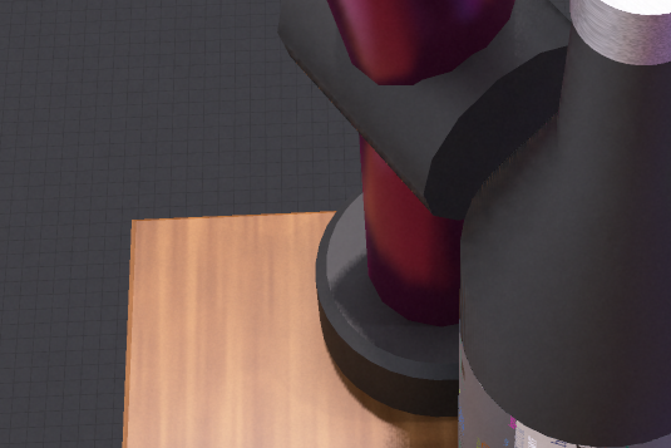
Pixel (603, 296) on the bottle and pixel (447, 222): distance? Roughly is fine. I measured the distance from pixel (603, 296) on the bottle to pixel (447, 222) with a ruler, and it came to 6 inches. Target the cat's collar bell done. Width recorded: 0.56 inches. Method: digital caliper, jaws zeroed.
6 inches
